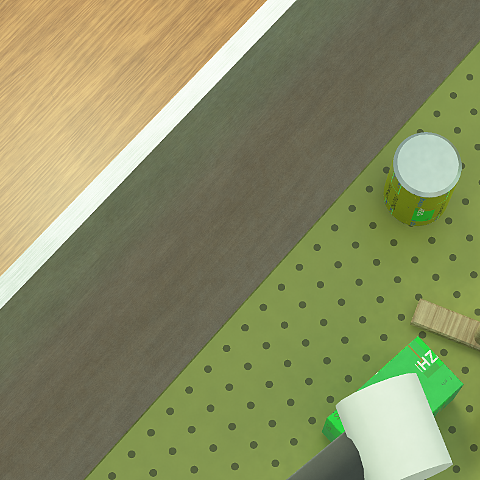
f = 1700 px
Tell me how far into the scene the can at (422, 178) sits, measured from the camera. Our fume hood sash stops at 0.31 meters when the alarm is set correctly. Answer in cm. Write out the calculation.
Real span ≈ 7.2 cm
Endpoints: (390, 165), (452, 192)
Span in the image = √((452 − 390)² + (192 − 165)²) = 68 px
Distance = focal length × real span ÷ span in the image = 1700 × 7.2 ÷ 68 = 180.0 cm
